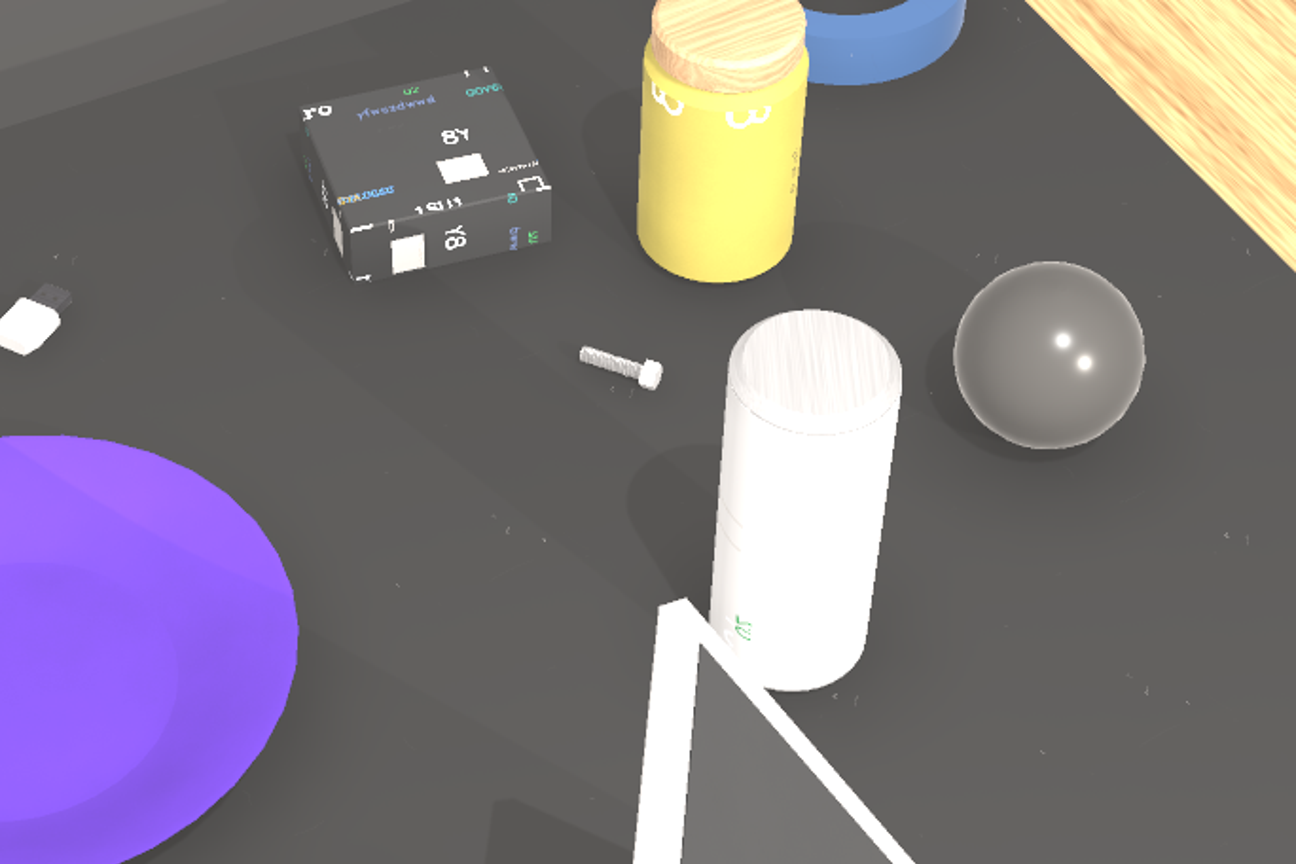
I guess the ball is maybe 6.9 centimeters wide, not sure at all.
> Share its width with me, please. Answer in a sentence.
The width across the ball works out to 6.4 centimeters.
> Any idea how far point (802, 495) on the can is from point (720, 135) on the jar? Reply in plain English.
Straight-line distance, point (802, 495) on the can to point (720, 135) on the jar: 19.6 centimeters.
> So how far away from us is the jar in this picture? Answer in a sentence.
The depth of the jar is 100 centimeters.
